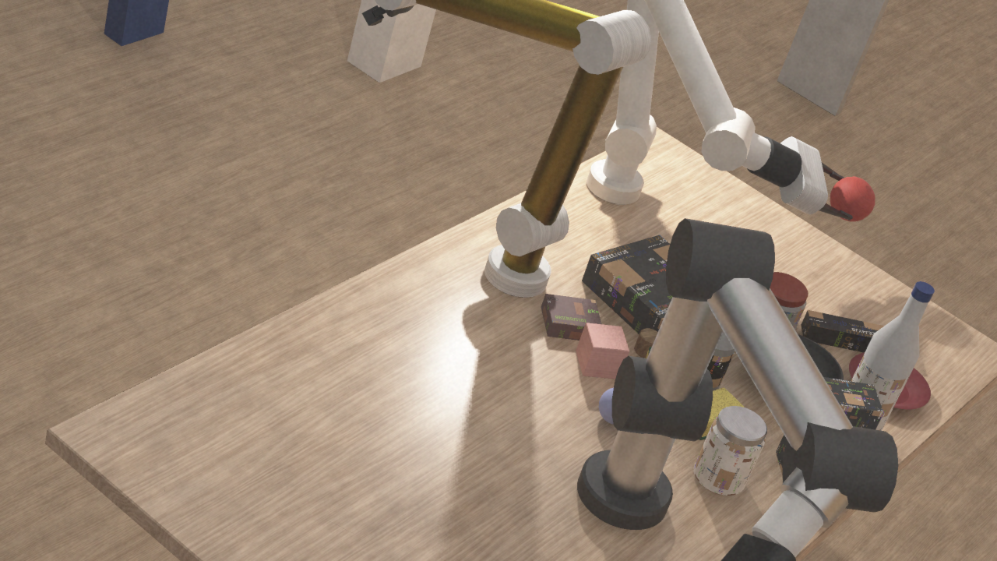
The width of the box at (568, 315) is 9 cm.
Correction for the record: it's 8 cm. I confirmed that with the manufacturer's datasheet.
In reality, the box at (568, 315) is 8 cm wide.
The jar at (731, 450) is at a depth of 227 cm.
